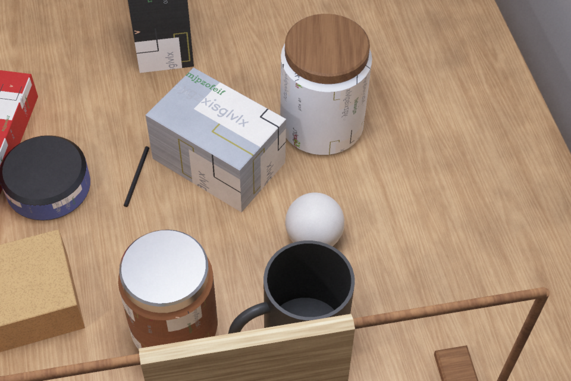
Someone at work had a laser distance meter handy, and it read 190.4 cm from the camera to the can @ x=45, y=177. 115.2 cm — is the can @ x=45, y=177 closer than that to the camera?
No
